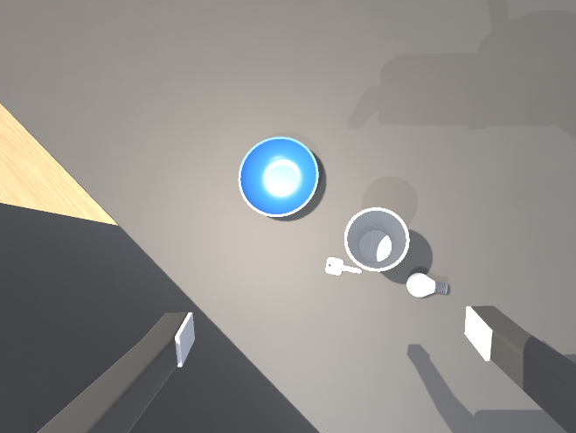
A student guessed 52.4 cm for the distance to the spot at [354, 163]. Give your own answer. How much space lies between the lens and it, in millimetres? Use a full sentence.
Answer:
The scene depth at the spot at [354, 163] is 547 mm.
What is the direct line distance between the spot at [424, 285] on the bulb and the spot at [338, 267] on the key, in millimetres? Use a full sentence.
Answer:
Going straight from the spot at [424, 285] on the bulb to the spot at [338, 267] on the key covers 107 mm.
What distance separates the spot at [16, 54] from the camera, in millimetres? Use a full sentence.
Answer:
The distance between the lens and the spot at [16, 54] is 683 mm.
